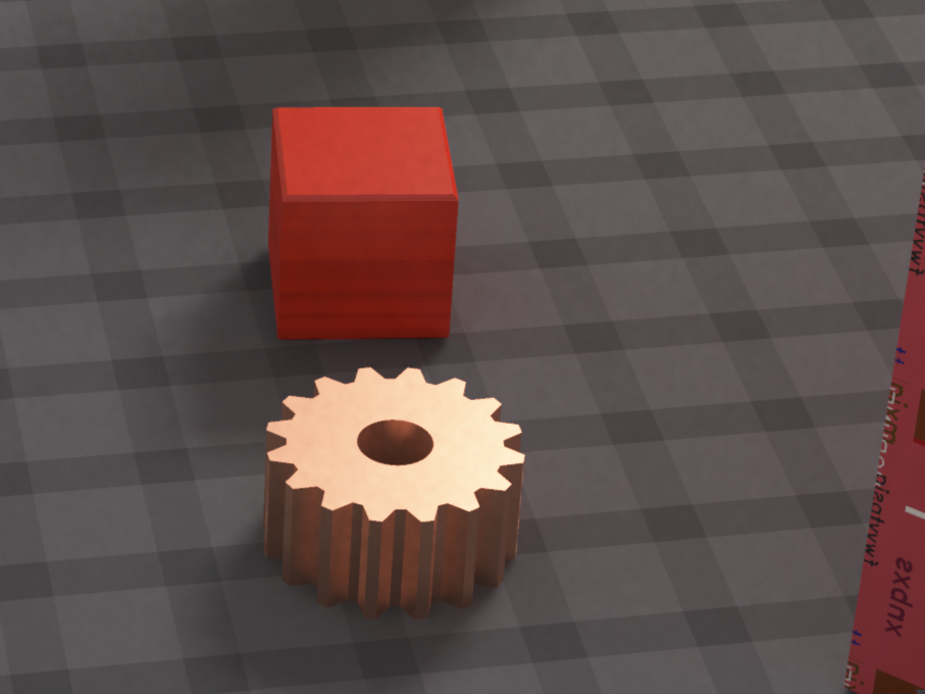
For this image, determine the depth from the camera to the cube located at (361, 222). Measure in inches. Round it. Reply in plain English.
Close to 26 inches.

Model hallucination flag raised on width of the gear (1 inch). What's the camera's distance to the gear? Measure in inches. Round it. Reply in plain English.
24 inches from the camera.

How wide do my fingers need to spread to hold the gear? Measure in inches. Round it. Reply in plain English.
I'd say 2 inches.

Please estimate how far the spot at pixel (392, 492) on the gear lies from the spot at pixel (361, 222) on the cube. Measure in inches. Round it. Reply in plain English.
They're about 3 inches apart.

